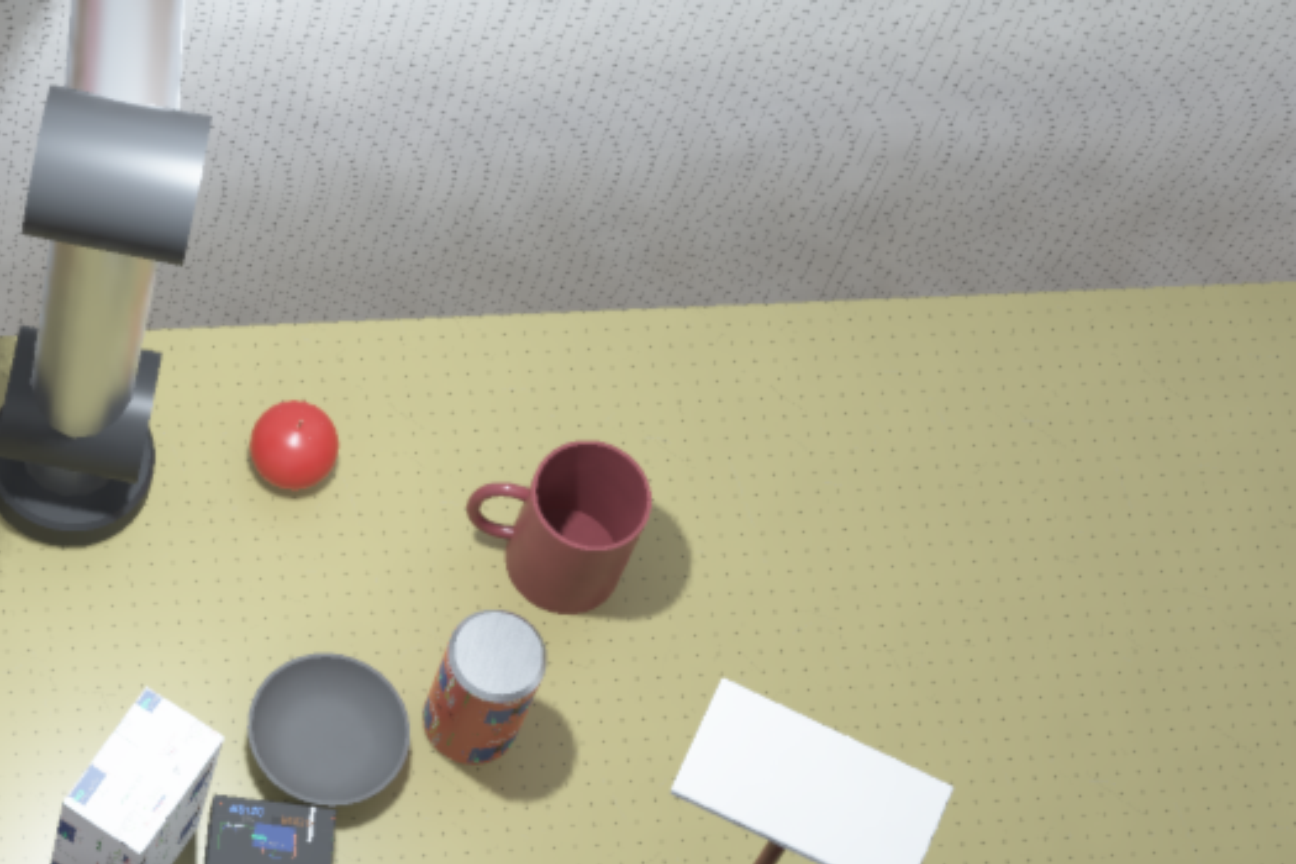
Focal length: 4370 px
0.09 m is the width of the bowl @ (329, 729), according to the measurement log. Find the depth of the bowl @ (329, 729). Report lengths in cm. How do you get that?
Actual size ≈ 9.0 cm, as given
Edges: (272, 673), (383, 785)
Size in pixels = √((383 − 272)² + (785 − 673)²) = 158 px
Depth = focal length × actual size ÷ size in pixels = 4370 × 9.0 ÷ 158 = 248.9 cm
